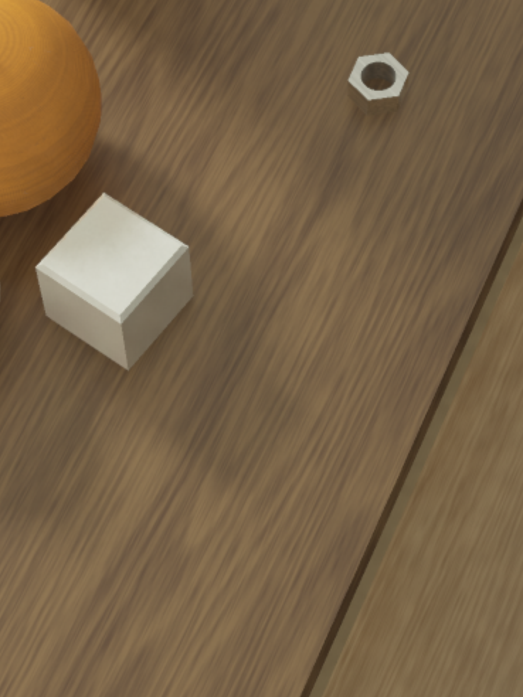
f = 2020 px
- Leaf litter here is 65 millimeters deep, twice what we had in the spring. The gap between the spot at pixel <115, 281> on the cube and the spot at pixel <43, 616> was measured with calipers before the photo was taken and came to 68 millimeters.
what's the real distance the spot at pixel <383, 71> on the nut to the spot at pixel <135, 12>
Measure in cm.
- 5.9 centimeters
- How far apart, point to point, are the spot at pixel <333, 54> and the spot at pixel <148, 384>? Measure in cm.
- 9.2 centimeters
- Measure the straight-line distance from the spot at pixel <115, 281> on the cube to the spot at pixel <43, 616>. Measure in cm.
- 6.8 centimeters
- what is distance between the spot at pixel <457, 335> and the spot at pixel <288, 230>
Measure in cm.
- 4.4 centimeters
